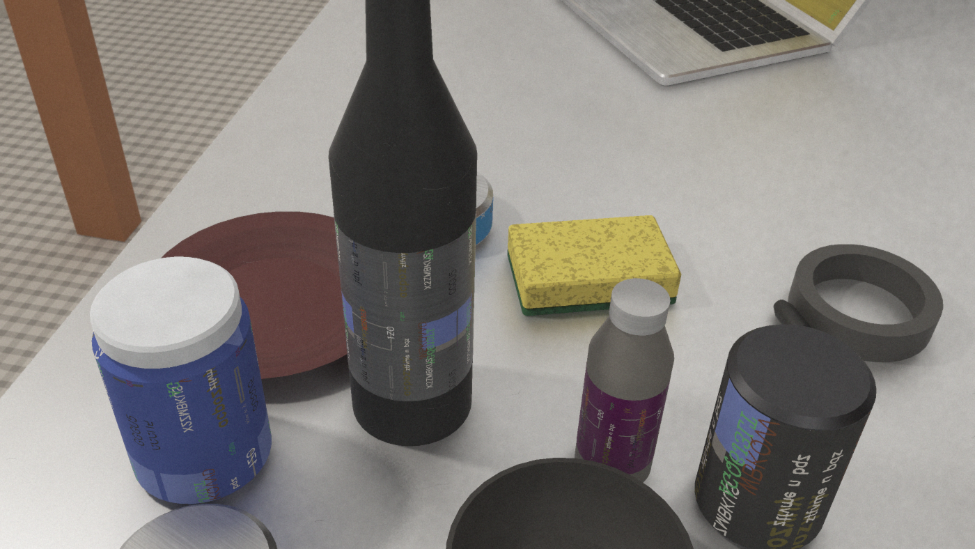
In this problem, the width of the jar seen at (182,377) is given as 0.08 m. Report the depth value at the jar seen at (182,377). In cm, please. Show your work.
Real size: about 8.0 cm, as given
Opposite edges: (110, 404), (256, 355)
Size in pixels = sqrt((256 - 110)^2 + (404 - 355)^2) = 154 px
Focal length: about 950 px
Distance from the camera = focal length * real size / size in pixels = 950 * 8.0 / 154 = 49.4 cm
